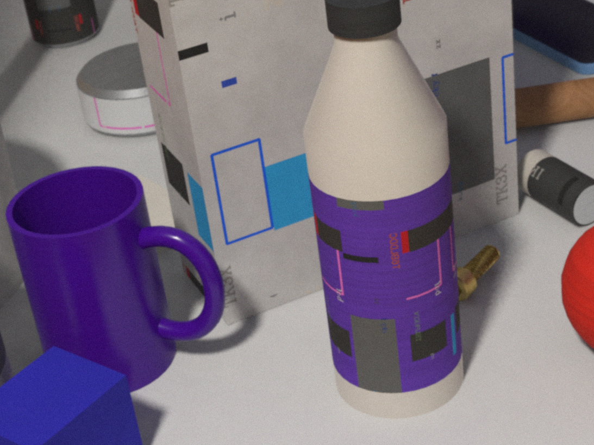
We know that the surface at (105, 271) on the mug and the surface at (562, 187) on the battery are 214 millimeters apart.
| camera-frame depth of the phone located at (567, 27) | 754 millimeters |
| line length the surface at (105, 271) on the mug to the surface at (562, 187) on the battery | 214 millimeters |
